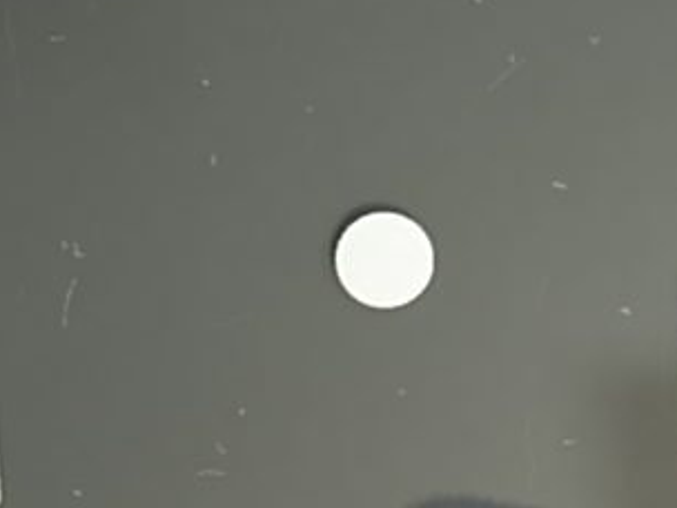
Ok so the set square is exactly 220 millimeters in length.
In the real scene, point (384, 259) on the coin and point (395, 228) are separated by 8 millimeters, point to point.
